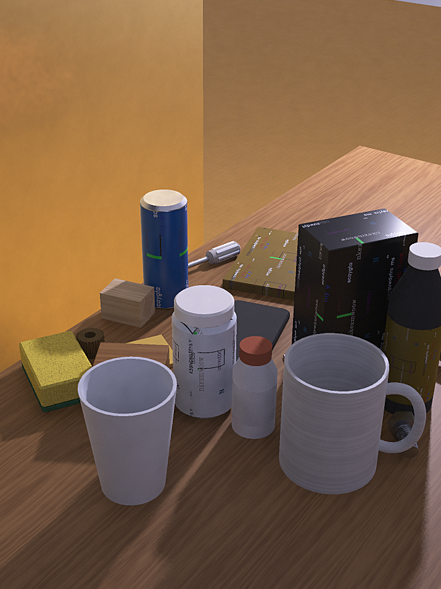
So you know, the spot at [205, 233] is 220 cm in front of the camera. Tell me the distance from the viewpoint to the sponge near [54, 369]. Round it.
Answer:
approx. 73 cm
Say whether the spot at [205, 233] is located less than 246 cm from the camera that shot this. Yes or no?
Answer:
yes
